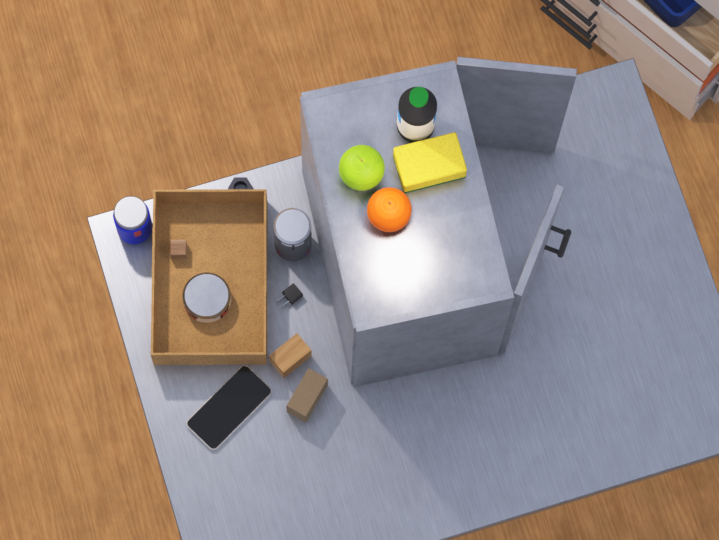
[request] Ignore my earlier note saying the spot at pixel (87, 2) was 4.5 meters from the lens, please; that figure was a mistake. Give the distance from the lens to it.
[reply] 5.39 meters.
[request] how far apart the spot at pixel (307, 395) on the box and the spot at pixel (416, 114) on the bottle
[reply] 0.61 meters.
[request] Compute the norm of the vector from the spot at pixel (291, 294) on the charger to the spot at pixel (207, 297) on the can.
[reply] 0.15 meters.
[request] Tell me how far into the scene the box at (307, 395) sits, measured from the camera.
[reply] 4.23 meters.
